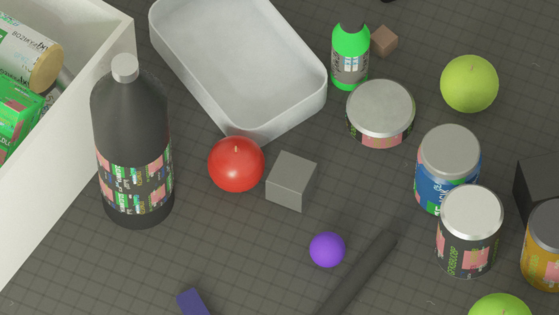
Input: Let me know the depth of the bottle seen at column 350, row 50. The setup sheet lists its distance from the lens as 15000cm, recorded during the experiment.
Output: I think there's been a mix-up: it looks like 288cm, not 15000cm.
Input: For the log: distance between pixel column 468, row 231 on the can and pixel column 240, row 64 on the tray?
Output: approximately 41cm
